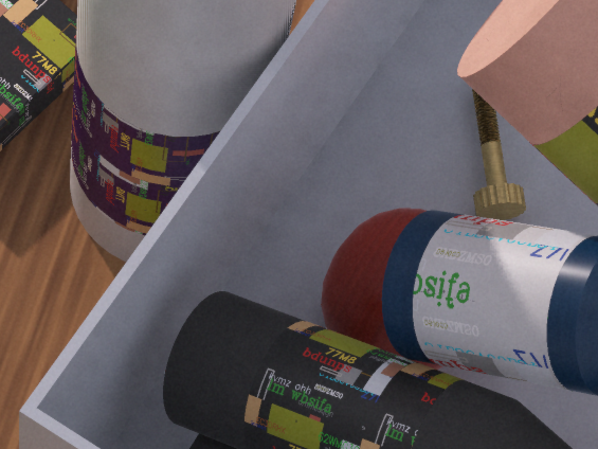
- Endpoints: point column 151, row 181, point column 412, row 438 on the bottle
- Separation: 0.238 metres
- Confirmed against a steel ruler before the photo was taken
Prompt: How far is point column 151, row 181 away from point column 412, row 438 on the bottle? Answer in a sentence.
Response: The straight-line distance between point column 412, row 438 on the bottle and point column 151, row 181 is 0.238 metres.

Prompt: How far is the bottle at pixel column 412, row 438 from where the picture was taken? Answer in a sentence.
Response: The depth of the bottle at pixel column 412, row 438 is 1.424 metres.

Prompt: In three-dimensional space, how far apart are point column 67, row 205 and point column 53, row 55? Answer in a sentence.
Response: The vector from point column 67, row 205 to point column 53, row 55 has a length of 0.091 metres.

